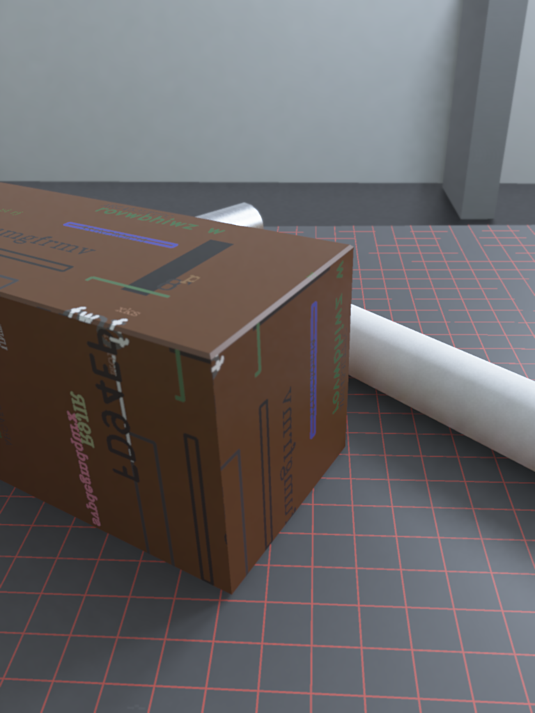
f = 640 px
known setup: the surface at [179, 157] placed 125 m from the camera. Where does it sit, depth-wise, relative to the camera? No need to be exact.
I think there's been a mix-up: it looks like 125 inches, not 125 m.
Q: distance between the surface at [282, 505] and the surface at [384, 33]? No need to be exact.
119 inches.
